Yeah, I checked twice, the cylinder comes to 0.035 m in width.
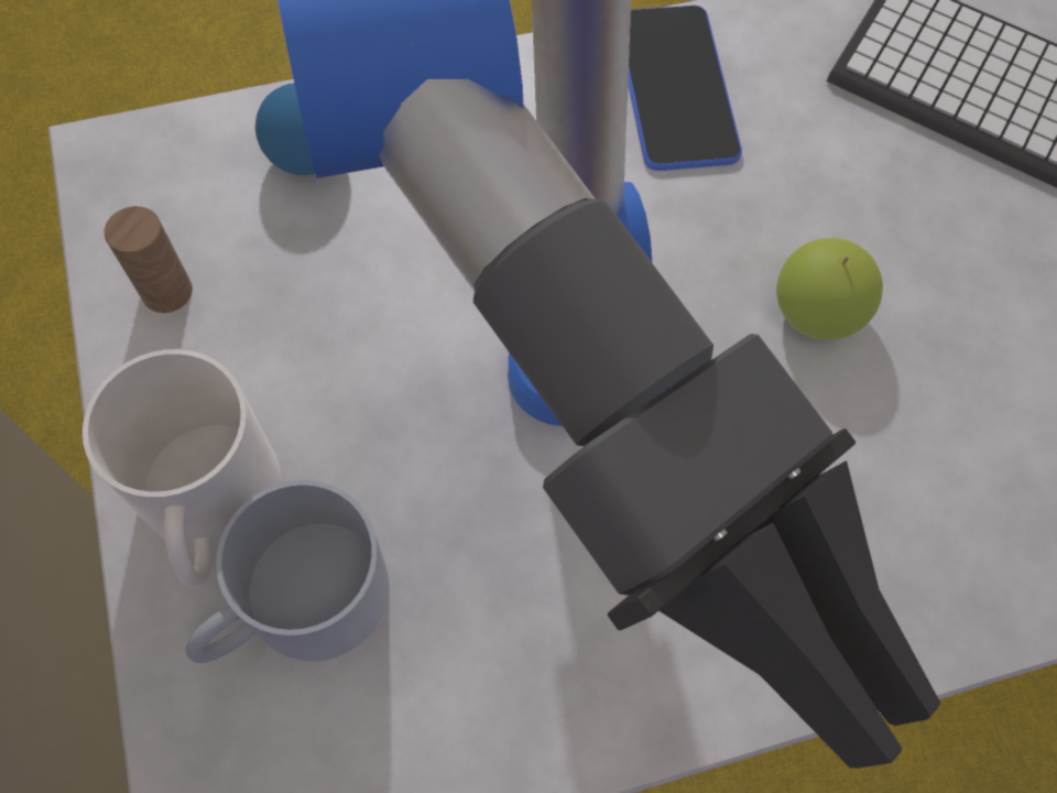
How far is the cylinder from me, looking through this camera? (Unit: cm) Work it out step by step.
True size = 3.5 cm (your figure)
Edge pixels: (125, 273), (172, 246)
Size in the image = √((172 - 125)² + (273 - 246)²) = 54 px
Focal length ≈ 1050 px
Depth = focal length · true size / size in the image = 1050 · 3.5 / 54 = 68.1 cm
